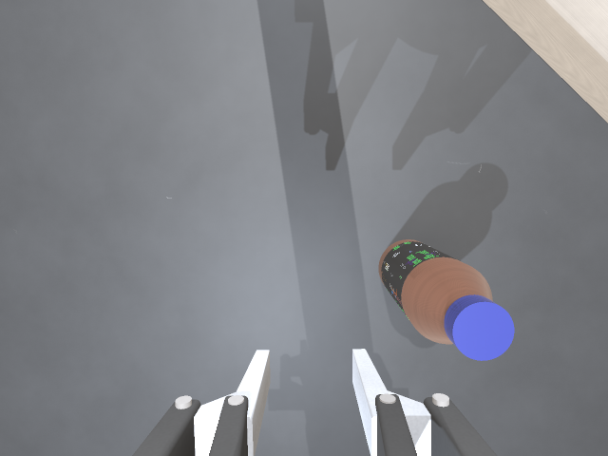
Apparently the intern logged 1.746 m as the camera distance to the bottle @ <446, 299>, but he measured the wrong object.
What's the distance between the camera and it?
~0.208 m
